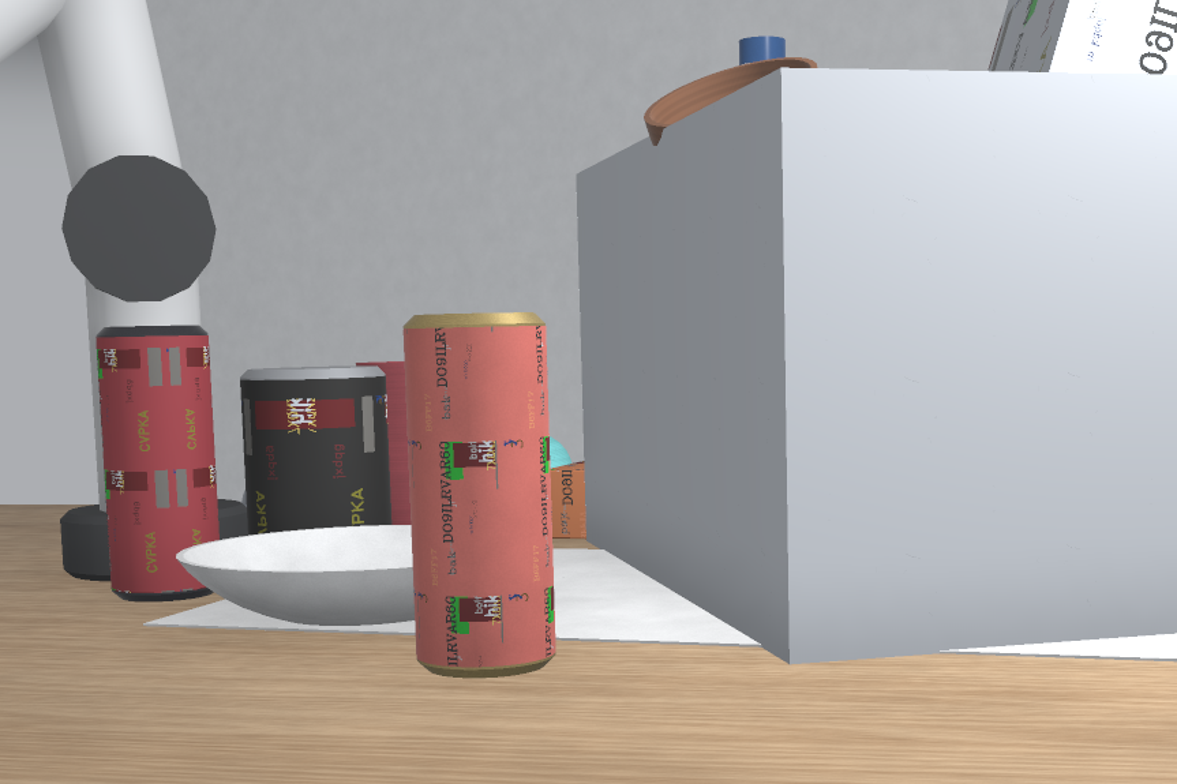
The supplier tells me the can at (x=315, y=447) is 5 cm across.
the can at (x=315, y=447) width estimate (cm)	5
